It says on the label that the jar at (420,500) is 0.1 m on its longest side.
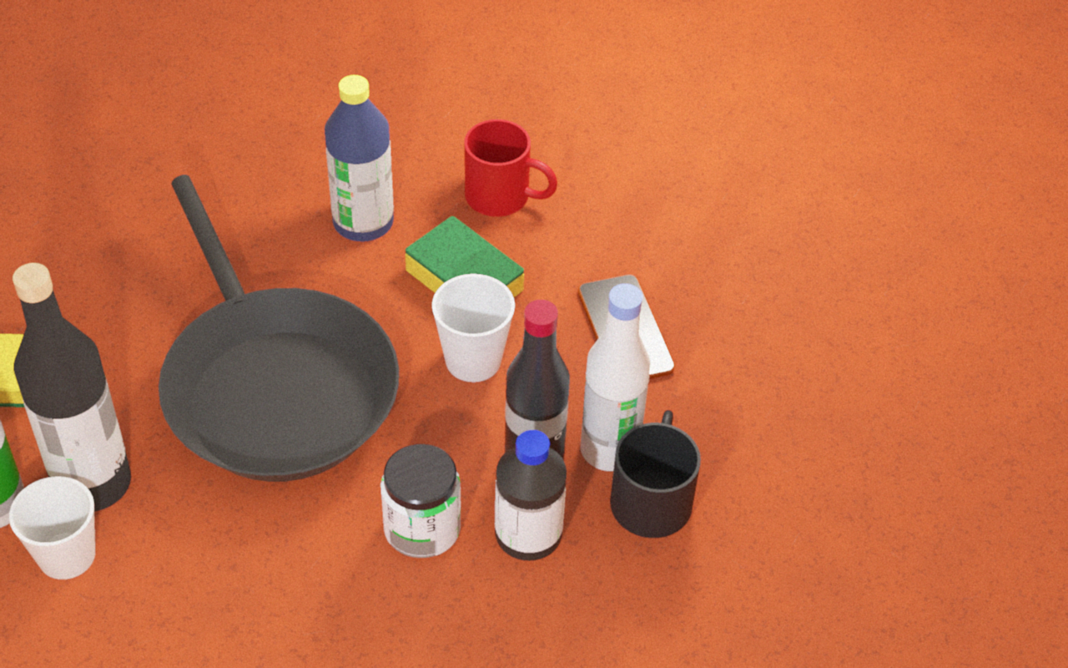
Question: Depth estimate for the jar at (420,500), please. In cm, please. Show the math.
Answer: Actual span ≈ 10.0 cm (given)
Edge pixels: (420, 443), (420, 557)
Span in the image = 557 - 443 = 114 px
Focal length ≈ 1690 px
Depth = focal length * actual span / span in the image = 1690 * 10.0 / 114 = 148.2 cm
